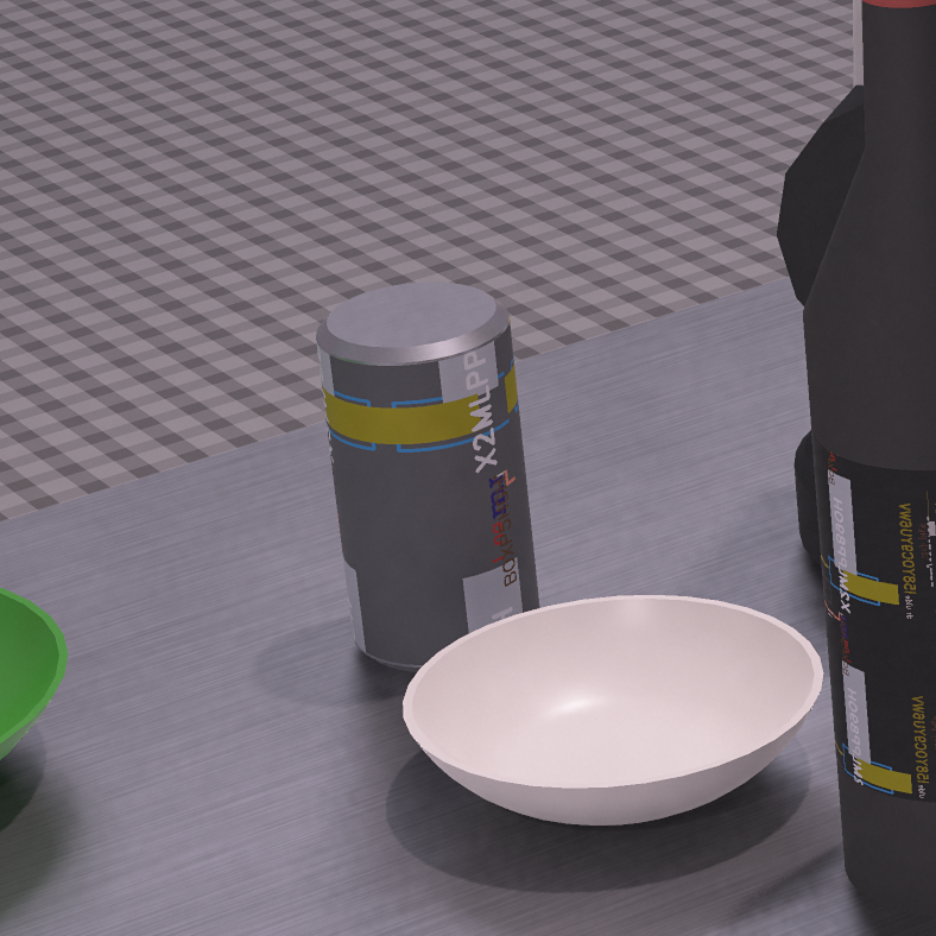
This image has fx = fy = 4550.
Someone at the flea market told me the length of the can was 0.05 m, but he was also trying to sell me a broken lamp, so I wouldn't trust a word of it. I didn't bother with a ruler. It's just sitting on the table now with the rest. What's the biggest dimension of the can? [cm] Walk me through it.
Distance ≈ 156.2 cm
Edges: (407, 284), (451, 643)
Span in pixels = √((451 - 407)² + (643 - 284)²) = 362 px
Real span = distance · span in pixels / focal length = 156.2 · 362 / 4550 = 12.4 cm
